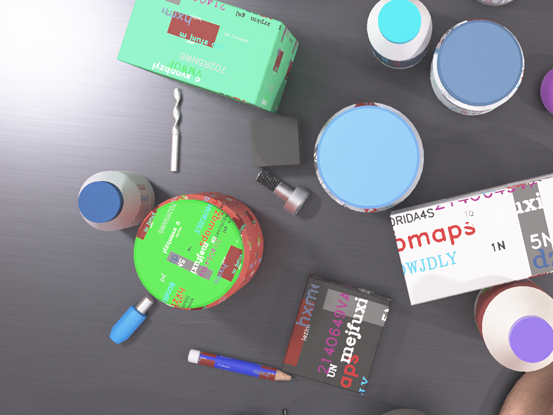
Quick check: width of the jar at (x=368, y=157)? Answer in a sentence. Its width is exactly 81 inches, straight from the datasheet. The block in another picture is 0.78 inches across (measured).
I think there's been a mix-up: it looks like 3.1 inches, not 81 inches.
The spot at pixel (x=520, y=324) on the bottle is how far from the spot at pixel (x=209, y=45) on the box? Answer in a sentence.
It comes to 11 inches.
